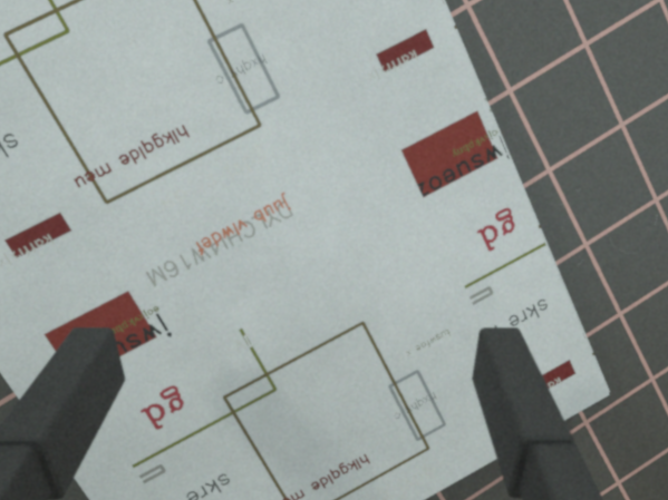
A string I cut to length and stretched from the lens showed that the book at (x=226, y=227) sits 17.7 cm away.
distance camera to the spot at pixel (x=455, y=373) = 19.5 cm
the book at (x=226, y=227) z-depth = 17.7 cm
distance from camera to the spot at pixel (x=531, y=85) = 20.8 cm
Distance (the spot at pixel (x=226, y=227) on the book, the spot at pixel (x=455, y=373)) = 9.9 cm
